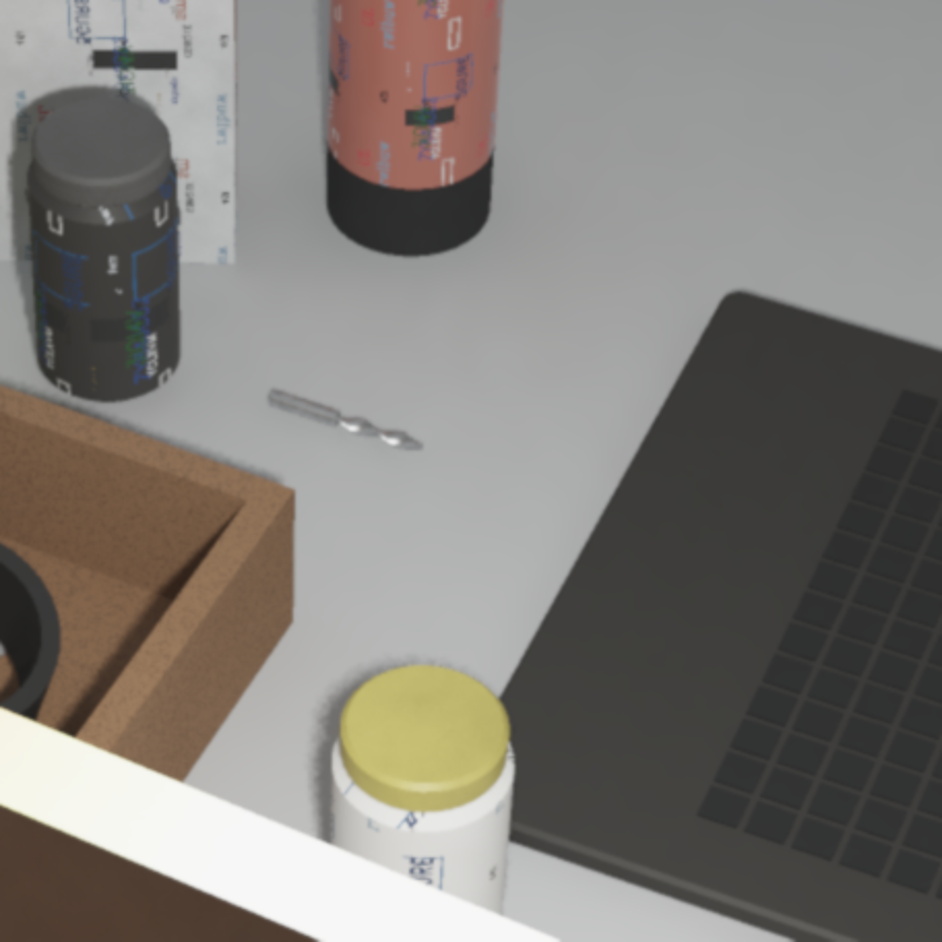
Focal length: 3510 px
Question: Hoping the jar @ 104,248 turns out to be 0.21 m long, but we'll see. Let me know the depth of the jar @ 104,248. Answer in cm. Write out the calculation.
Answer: Physical size ~ 13.2 cm
Edge pixels: (99, 97), (109, 401)
Size in the image = sqrt((109 - 99)**2 + (401 - 97)**2) = 304 px
Distance = focal length * physical size / size in the image = 3510 * 13.2 / 304 = 152.4 cm
